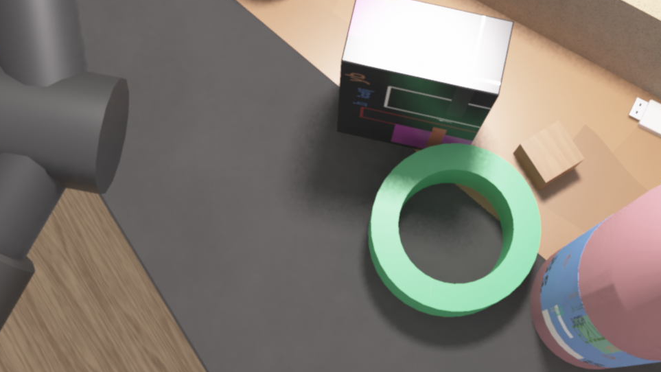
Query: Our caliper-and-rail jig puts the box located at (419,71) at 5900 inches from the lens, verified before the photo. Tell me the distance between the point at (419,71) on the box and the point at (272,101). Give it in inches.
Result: 7.9 inches.
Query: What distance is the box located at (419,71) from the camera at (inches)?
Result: 5900 inches can't be right. It looks like about 26 inches.
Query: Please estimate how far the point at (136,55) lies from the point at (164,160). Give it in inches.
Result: 3.2 inches.
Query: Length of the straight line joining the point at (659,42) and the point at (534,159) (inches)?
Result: 4.4 inches.
